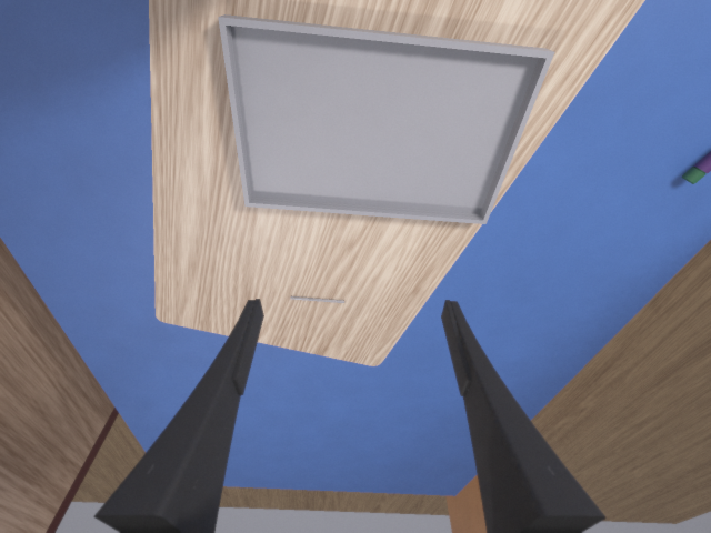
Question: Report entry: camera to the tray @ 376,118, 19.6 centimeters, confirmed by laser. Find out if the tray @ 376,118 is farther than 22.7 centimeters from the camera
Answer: no

